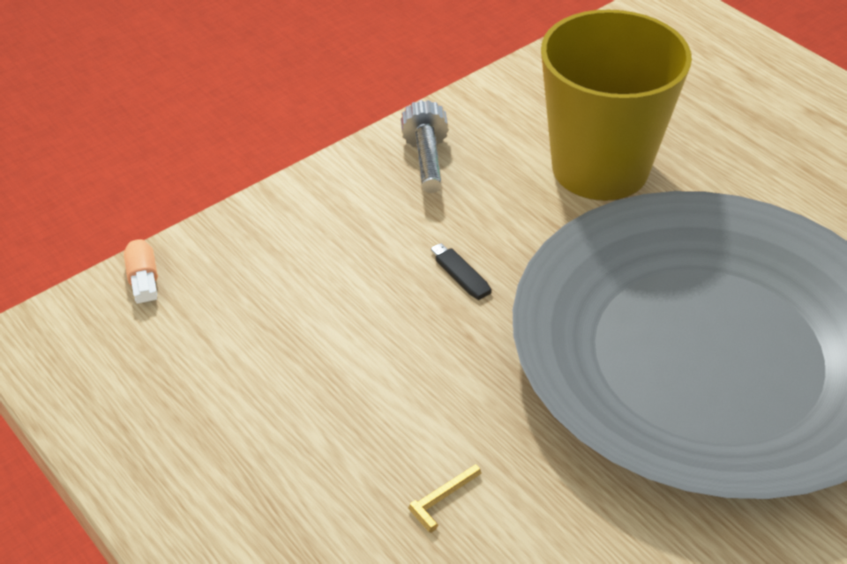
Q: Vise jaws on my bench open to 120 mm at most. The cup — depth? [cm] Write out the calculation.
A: Real size: about 7.0 cm
Opposite edges: (546, 105), (675, 105)
Size in pixels = 675 - 546 = 129 px
Focal length: about 1190 px
Depth = focal length * real size / size in pixels = 1190 * 7.0 / 129 = 64.6 cm
